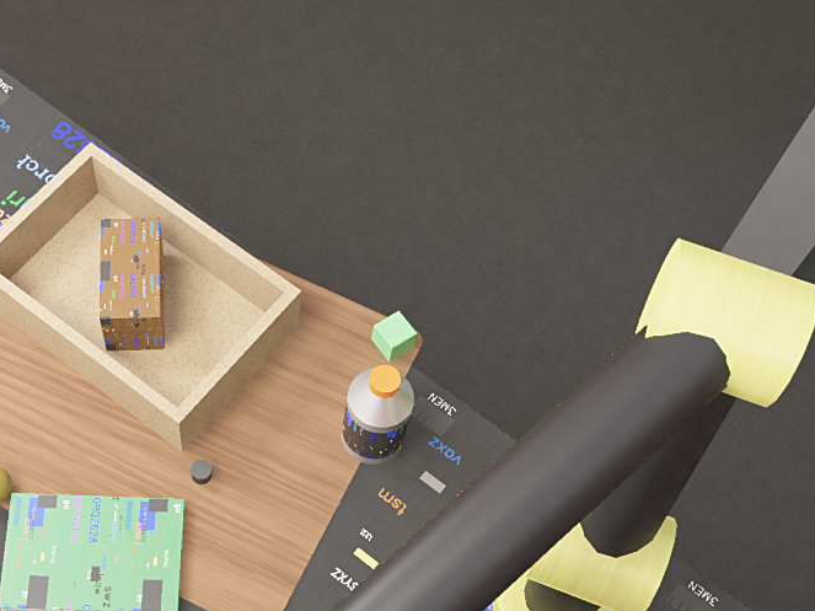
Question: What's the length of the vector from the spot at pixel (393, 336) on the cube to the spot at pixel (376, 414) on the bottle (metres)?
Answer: approx. 0.15 m

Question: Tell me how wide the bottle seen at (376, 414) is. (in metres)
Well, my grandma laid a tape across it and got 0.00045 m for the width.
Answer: About 0.06 m, going by the photo. Is 0.00045 m a typo?

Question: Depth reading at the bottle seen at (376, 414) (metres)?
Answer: approx. 1.24 m

